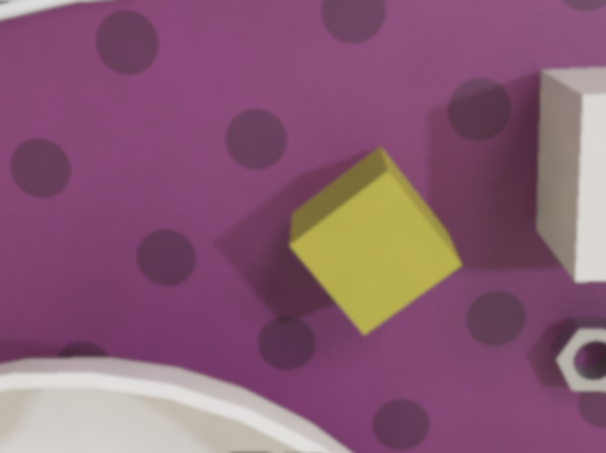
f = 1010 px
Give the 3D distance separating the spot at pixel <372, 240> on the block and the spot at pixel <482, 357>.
0.056 meters
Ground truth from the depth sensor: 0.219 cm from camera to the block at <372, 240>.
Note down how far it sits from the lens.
About 0.219 meters, going by the photo. Is 0.219 cm a typo?
